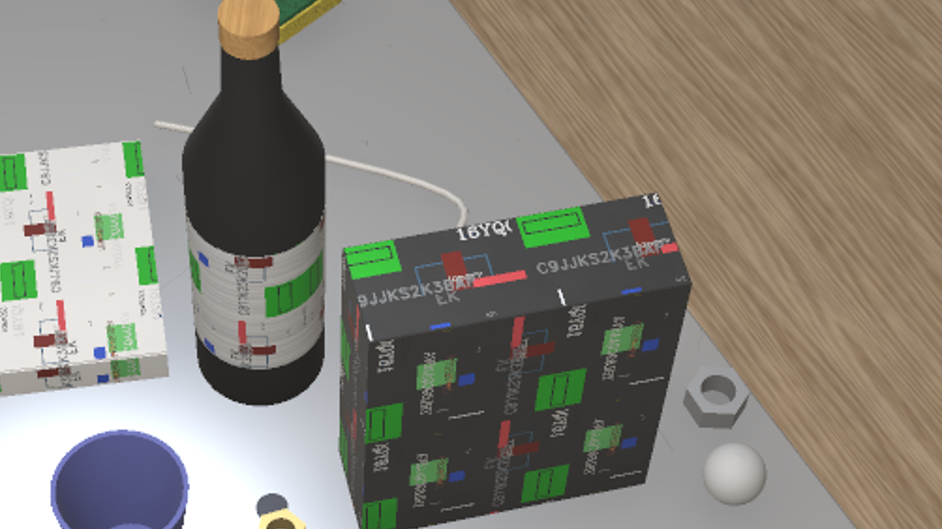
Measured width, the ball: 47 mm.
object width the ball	47 mm
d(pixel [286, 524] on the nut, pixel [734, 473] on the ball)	346 mm
